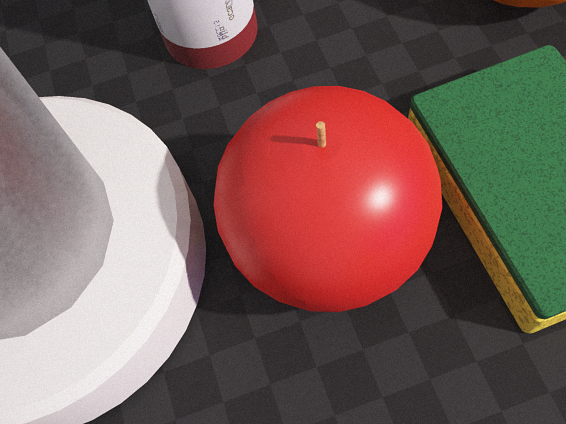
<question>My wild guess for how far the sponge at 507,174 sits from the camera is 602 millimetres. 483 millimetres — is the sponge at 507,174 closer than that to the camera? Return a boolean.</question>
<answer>true</answer>
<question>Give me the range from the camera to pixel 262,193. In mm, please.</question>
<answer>181 millimetres</answer>
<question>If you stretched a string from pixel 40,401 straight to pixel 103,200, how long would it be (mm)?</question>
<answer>71 millimetres</answer>
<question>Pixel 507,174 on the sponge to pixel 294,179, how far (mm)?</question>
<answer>92 millimetres</answer>
